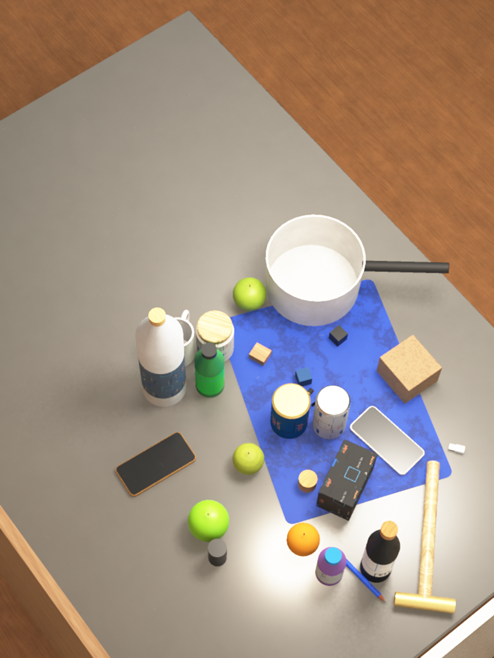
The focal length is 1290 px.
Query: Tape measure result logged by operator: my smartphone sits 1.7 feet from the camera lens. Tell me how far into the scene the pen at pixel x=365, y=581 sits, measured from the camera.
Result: 7.9 feet.
